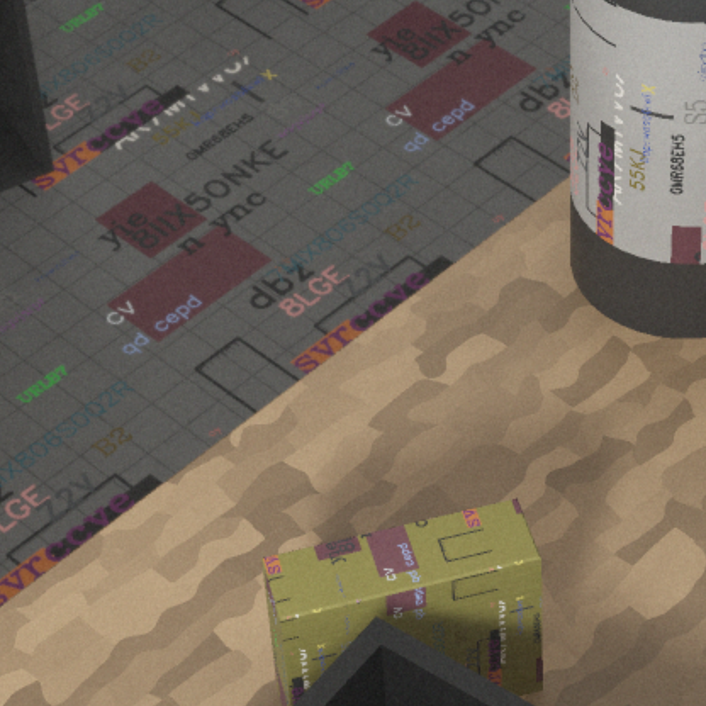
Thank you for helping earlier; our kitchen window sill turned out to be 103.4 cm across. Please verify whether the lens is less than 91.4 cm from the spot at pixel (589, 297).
no

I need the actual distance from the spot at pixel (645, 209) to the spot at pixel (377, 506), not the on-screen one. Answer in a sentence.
Measured in 3D, the distance from the spot at pixel (645, 209) to the spot at pixel (377, 506) is 14.6 cm.

